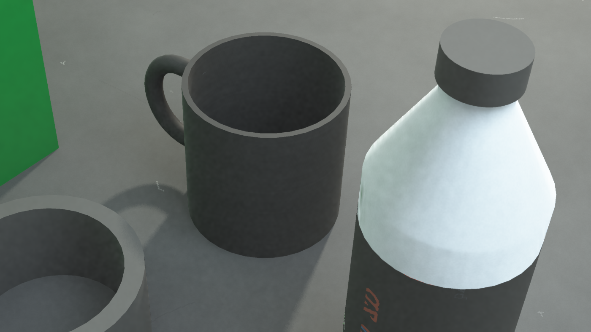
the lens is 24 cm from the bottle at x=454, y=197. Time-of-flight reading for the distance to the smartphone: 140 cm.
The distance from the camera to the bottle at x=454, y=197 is 24 cm.
